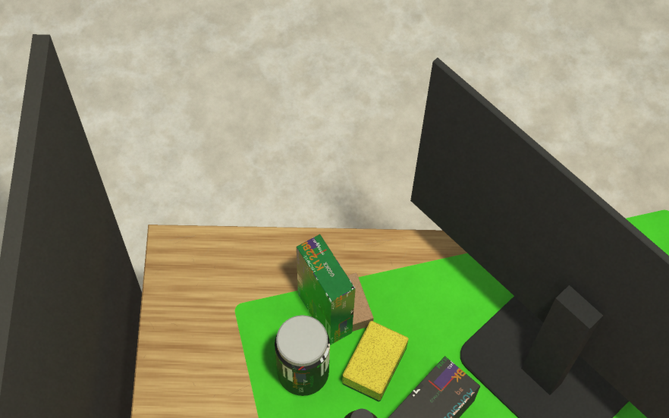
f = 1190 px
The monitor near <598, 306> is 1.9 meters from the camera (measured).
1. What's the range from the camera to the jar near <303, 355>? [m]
Approximately 2.06 meters.
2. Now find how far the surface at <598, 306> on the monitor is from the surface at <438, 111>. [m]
Approximately 0.4 meters.
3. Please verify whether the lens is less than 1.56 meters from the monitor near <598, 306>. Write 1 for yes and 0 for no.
0
